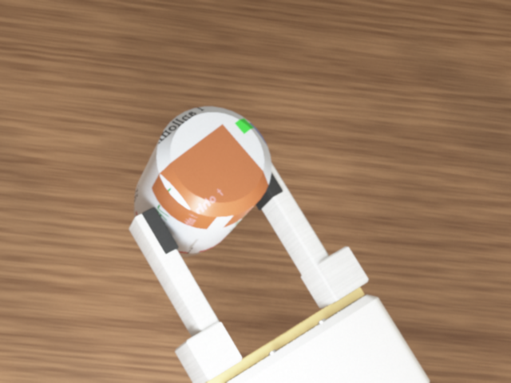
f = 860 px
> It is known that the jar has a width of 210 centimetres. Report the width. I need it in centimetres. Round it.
It looks closer to 6 centimetres, so I'd double-check that 210 centimetres.
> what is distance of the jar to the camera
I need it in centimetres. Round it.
Roughly 44 centimetres.
